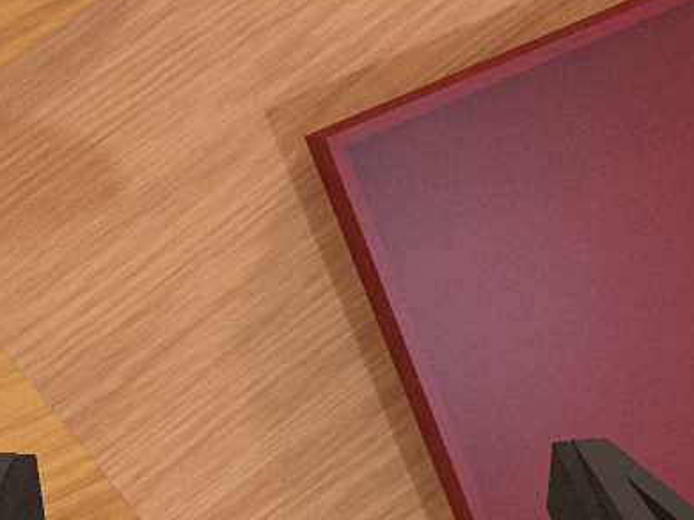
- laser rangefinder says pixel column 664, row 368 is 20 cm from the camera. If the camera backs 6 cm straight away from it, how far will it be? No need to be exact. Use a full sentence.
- That would be 26 cm.
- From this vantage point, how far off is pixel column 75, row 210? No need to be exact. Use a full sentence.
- The range from the camera to pixel column 75, row 210 is 17 cm.
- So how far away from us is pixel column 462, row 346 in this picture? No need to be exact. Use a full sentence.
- The range from the camera to pixel column 462, row 346 is 19 cm.
